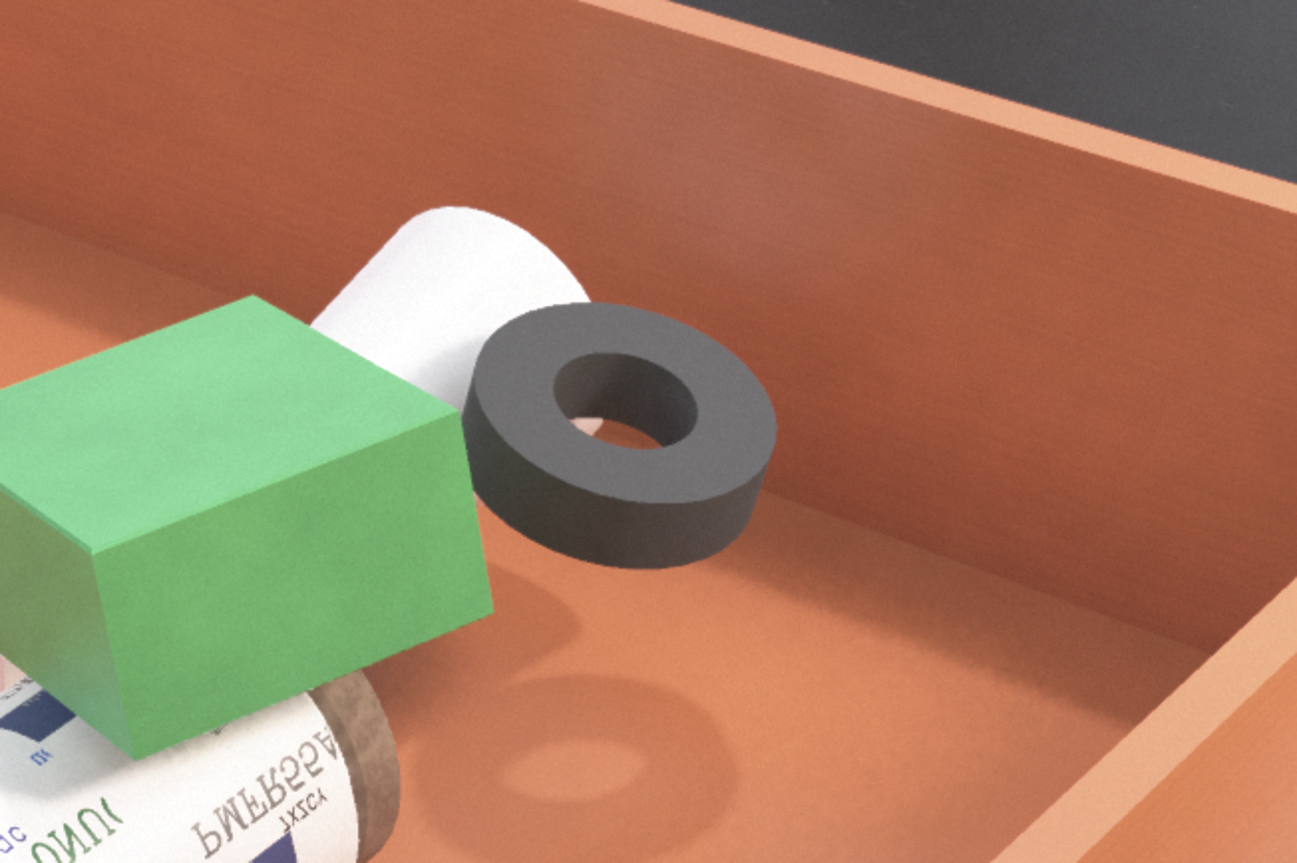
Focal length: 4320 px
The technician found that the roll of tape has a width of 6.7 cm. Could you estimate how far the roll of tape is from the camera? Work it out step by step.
Real size = 6.7 cm (given)
Opposite edges: (469, 387), (760, 484)
Size in pixels = √((760 − 469)² + (484 − 387)²) = 307 px
Distance from the camera = focal length × real size ÷ size in pixels = 4320 × 6.7 ÷ 307 = 94.3 cm
